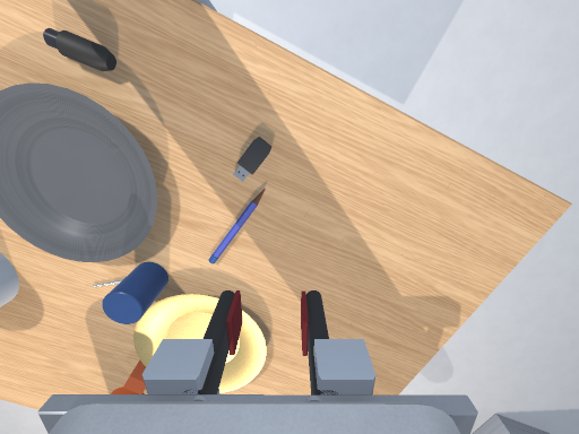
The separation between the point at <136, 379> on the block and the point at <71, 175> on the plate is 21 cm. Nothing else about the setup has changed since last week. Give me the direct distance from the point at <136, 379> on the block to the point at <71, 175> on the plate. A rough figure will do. It comes to 21 cm.
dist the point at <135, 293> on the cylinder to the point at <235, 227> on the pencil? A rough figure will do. It comes to 9 cm.
